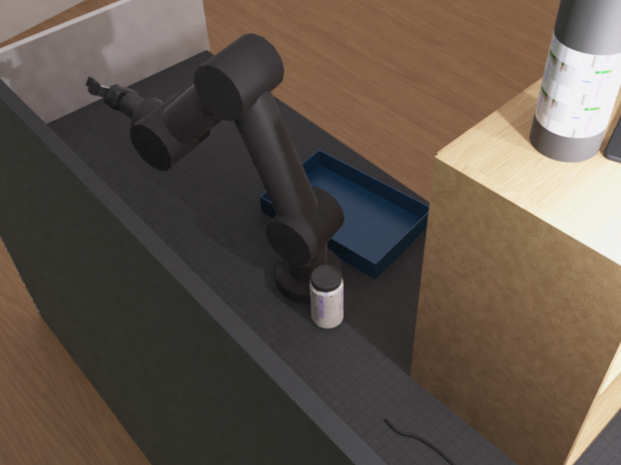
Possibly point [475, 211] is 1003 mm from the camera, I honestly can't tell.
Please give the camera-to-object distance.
Close to 912 mm.

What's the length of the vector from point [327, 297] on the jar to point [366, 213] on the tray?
I'd say 339 mm.

